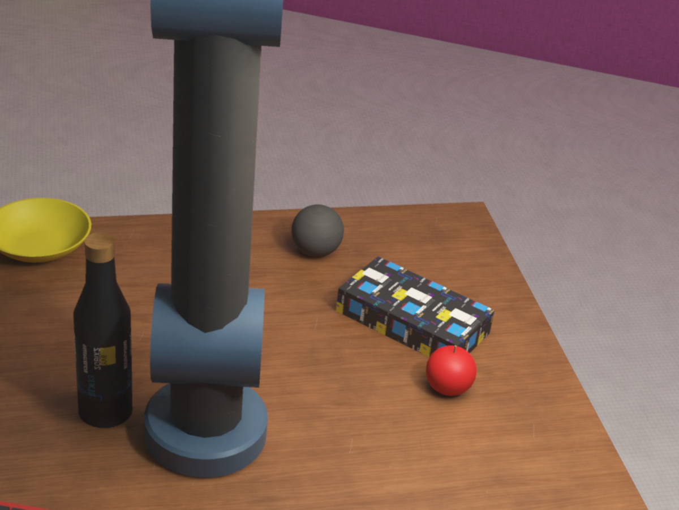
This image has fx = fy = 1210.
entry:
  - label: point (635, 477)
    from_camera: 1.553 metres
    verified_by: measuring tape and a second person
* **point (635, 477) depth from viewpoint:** 1.553 metres.
